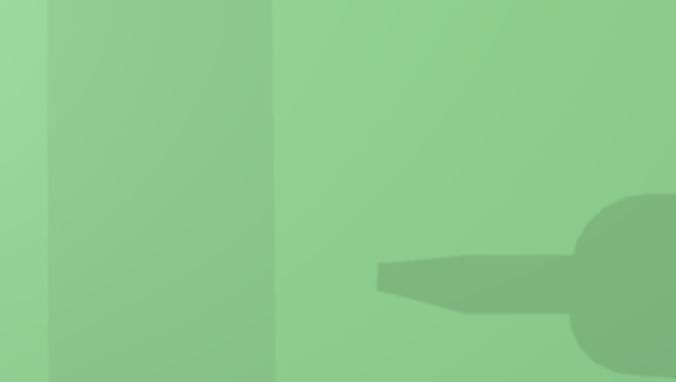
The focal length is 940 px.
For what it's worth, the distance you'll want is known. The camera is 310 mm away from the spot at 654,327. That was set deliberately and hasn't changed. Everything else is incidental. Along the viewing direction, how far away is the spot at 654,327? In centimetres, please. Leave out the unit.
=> 31
